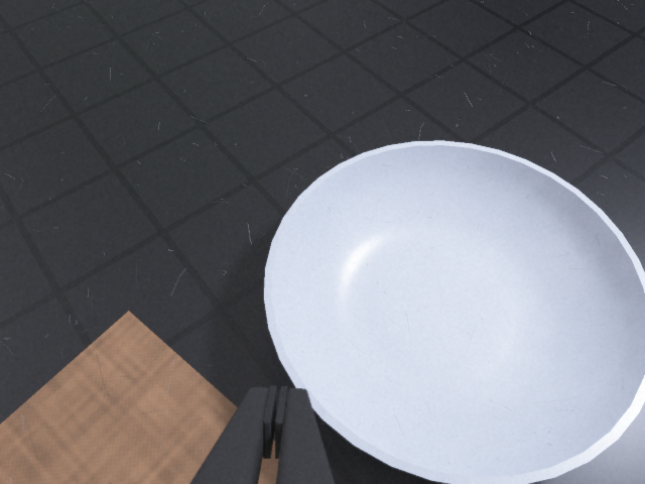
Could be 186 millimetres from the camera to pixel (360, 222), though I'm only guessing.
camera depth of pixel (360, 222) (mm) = 246
